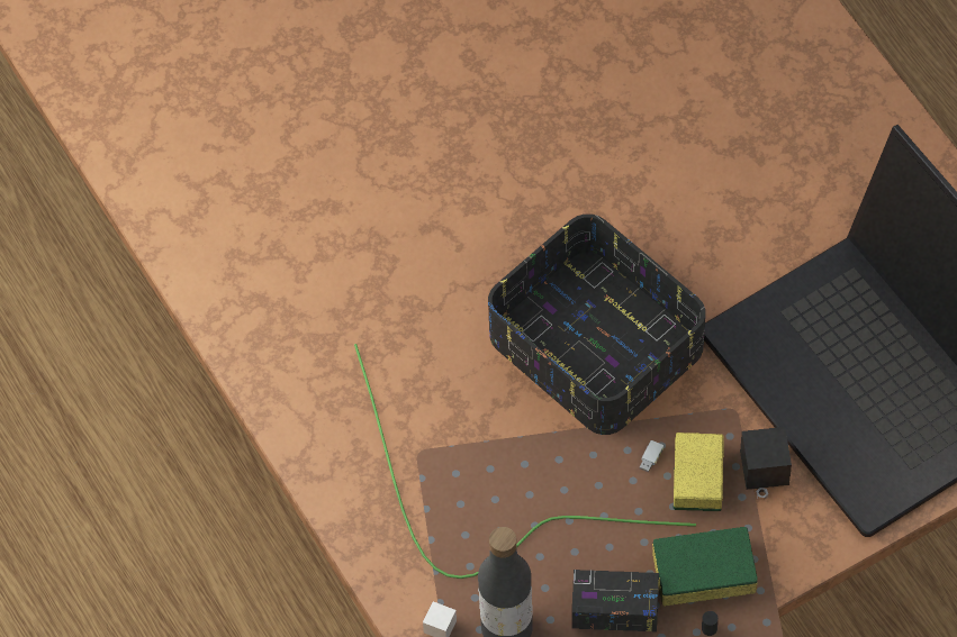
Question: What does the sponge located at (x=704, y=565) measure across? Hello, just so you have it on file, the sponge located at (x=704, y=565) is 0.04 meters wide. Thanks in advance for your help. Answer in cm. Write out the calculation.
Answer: Actual span = 4.0 cm (as stated)
There's nothing to calculate: the width is 4.0 cm.
